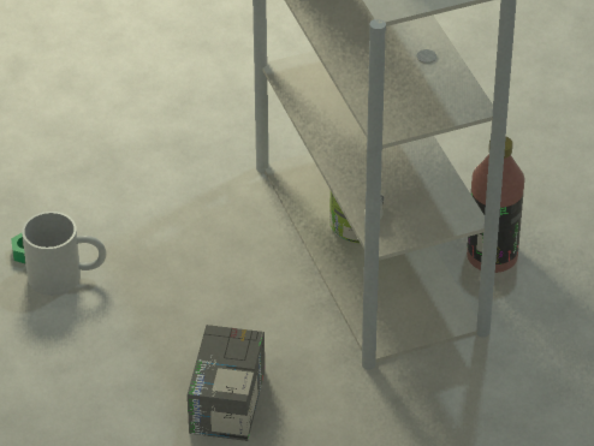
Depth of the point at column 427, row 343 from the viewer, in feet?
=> 9.7
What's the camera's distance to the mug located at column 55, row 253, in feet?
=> 9.8
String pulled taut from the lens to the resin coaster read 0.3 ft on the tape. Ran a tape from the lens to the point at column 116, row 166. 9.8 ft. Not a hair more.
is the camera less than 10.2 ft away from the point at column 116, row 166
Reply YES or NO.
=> YES
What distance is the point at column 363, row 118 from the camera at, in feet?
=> 8.3
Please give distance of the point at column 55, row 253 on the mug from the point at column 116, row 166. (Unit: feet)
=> 0.8
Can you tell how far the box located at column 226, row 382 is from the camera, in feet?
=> 8.6
